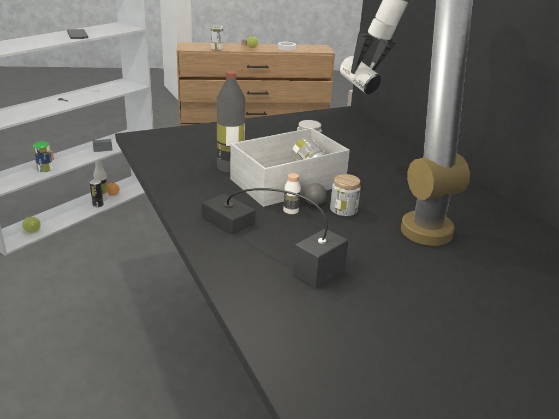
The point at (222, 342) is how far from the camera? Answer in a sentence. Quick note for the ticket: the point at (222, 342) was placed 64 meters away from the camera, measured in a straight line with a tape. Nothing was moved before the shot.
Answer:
64 meters can't be right. It looks like about 2.02 meters.
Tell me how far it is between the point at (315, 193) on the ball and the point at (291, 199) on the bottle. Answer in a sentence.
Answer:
The distance is about 0.08 meters.
